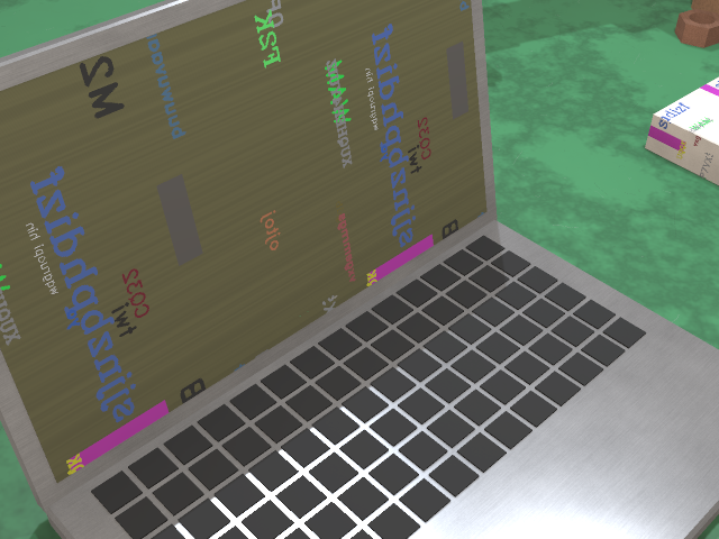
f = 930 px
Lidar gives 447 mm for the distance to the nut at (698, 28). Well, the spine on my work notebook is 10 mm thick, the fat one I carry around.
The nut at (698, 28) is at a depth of 447 mm.
